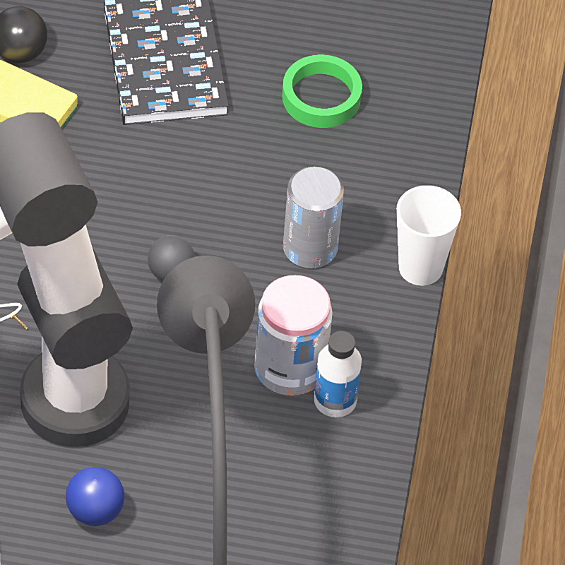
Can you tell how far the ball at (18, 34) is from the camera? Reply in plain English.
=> I'd say 4.08 m.
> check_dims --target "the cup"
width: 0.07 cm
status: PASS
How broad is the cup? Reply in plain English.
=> About 0.07 m, going by the photo. Is 0.07 cm a typo?
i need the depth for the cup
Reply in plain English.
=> 3.94 m or so.
